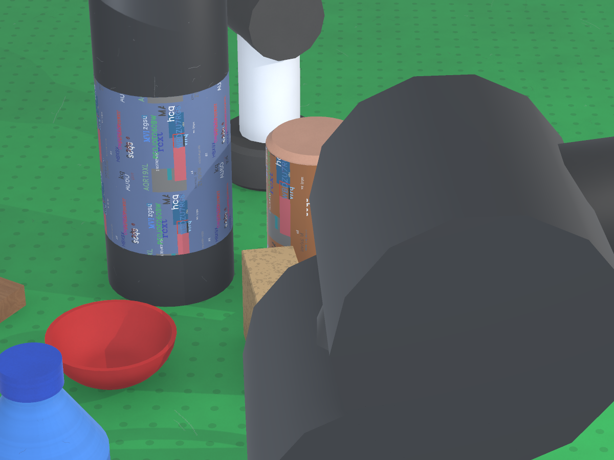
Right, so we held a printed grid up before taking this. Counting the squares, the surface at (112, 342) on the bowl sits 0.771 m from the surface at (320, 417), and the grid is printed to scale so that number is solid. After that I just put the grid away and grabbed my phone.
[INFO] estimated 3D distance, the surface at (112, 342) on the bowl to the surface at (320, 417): 0.771 m.
